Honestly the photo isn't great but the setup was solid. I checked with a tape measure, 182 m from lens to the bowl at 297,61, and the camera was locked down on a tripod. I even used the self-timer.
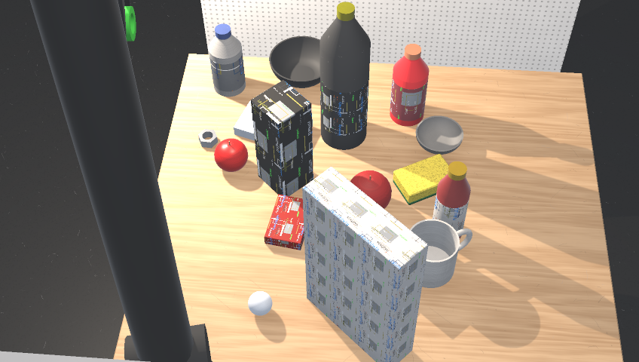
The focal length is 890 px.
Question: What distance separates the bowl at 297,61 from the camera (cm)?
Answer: That 182 m doesn't fit this picture. I'd estimate 182 centimeters.

